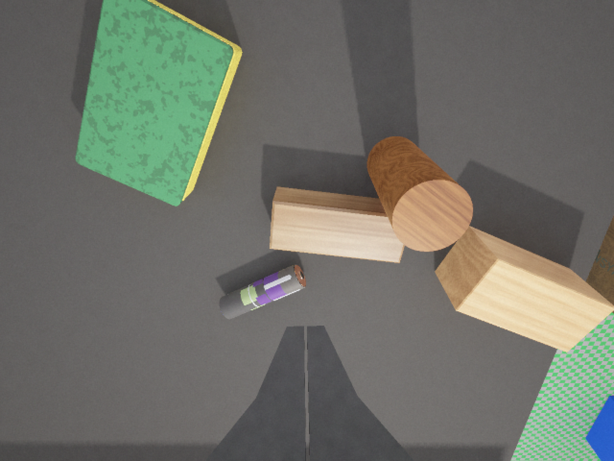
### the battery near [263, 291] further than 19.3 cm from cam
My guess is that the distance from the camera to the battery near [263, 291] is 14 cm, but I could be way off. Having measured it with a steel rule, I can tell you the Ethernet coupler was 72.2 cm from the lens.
yes

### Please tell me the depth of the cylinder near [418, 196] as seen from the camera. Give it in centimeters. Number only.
13.6

